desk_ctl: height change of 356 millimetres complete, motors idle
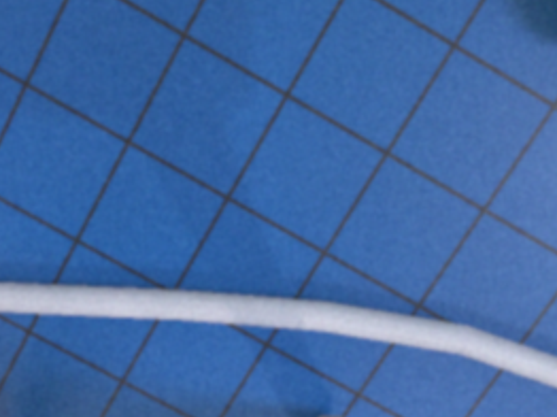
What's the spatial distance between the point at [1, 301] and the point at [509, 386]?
104 millimetres
